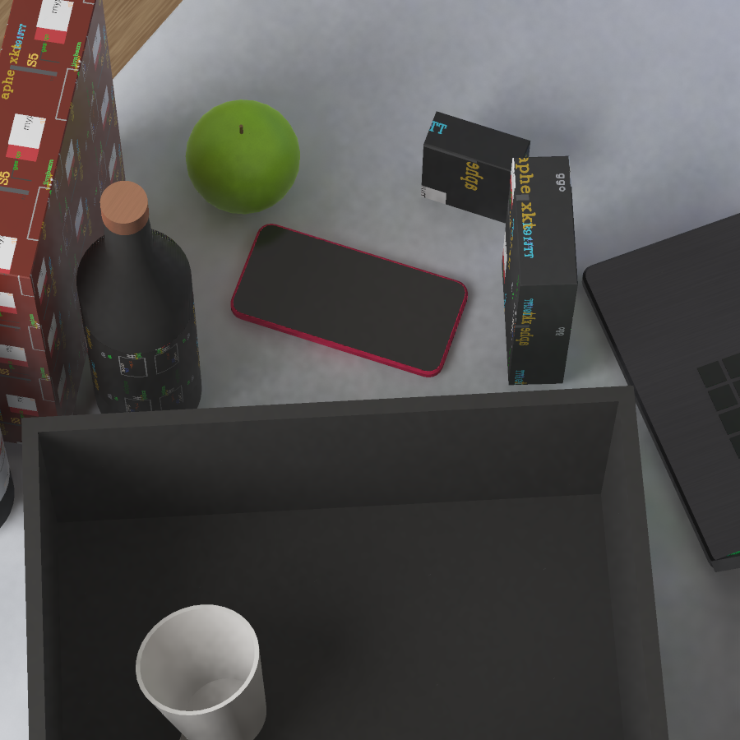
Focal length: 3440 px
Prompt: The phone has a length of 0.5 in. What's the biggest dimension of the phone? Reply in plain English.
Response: 0.5 in can't be right. It looks like about 0.5 feet.

